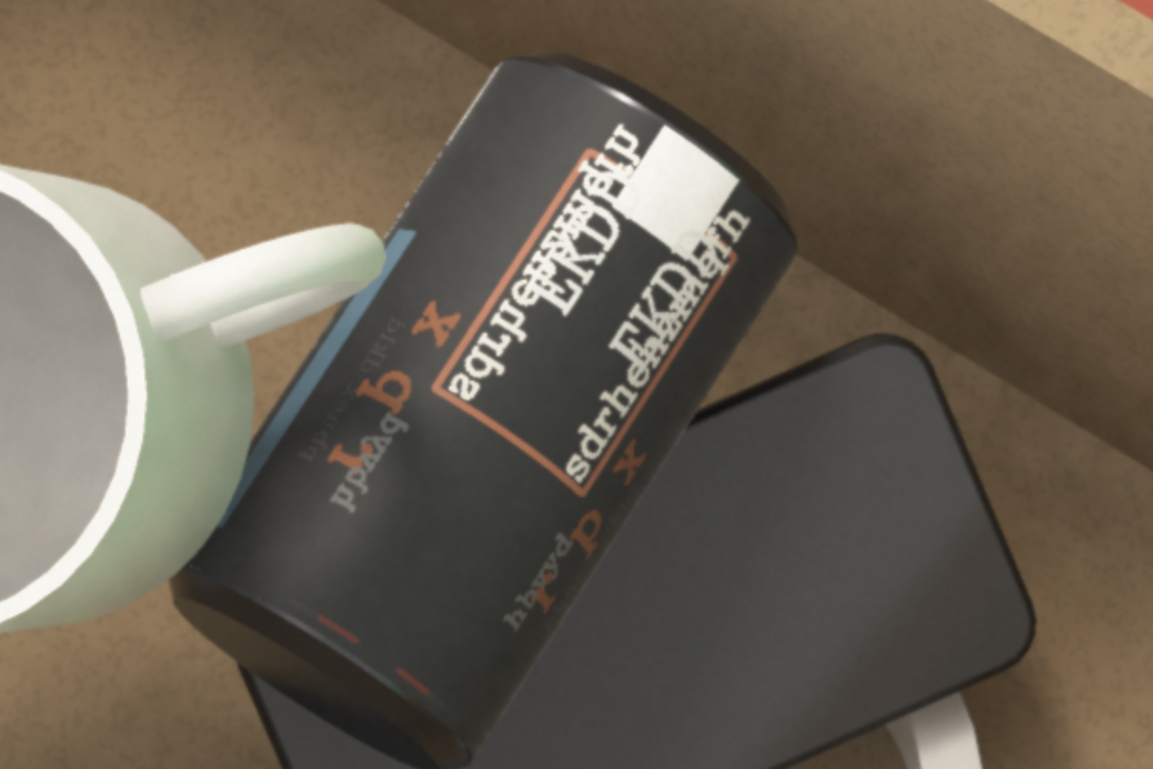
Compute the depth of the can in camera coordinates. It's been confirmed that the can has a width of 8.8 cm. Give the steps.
Actual size ≈ 8.8 cm (as stated)
Edge pixels: (336, 309), (636, 501)
Size in pixels = √((636 − 336)² + (501 − 309)²) = 356 px
Focal length ≈ 5750 px
Distance from the camera = focal length × actual size / size in pixels = 5750 × 8.8 / 356 = 142.1 cm
